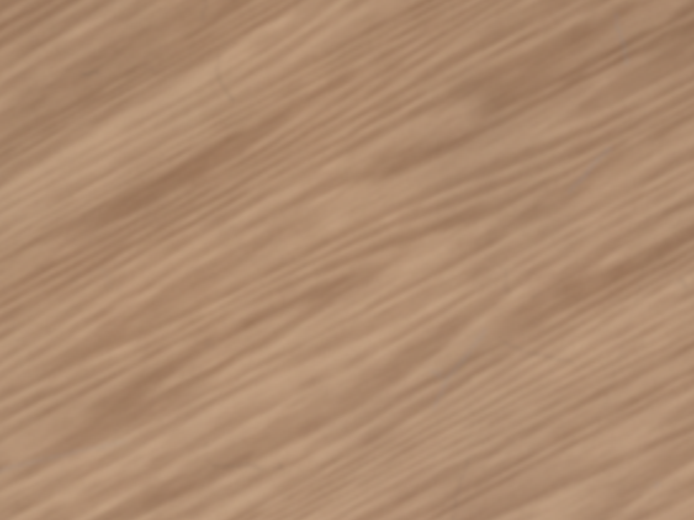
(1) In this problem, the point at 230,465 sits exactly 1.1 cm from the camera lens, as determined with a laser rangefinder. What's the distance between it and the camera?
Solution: Roughly 29.1 cm. The 1.1 cm figure must have the wrong number or unit.
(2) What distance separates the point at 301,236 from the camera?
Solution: 28.5 cm
